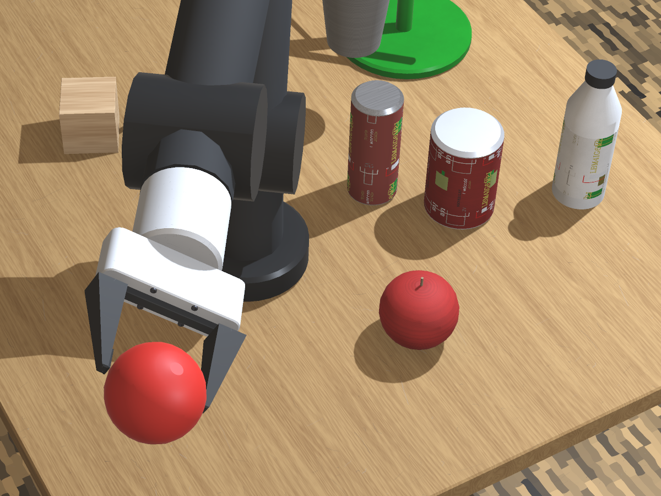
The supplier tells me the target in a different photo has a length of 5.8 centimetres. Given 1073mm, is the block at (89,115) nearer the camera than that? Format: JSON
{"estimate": false}
